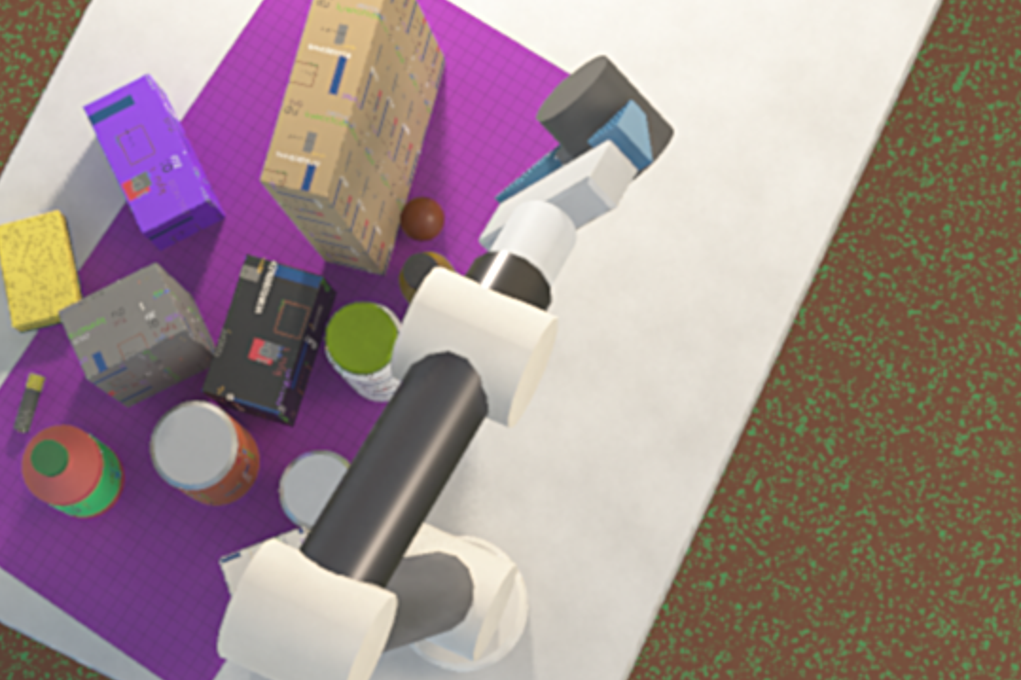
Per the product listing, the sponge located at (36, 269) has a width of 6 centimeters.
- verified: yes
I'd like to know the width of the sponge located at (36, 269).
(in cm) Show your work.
Real span: about 6.0 cm, as given
So the width is 6.0 cm.
